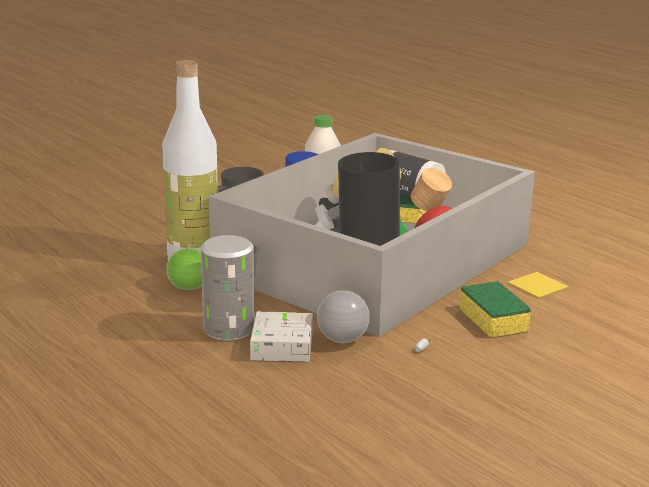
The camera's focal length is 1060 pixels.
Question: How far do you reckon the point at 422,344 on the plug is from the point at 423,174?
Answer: ~12.2 in

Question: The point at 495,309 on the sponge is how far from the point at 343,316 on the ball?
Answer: ~8.1 in

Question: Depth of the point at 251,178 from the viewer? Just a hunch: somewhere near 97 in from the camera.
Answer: ~67.4 in

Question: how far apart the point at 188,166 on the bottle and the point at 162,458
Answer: ~19.4 in

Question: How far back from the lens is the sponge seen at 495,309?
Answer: ~54 in

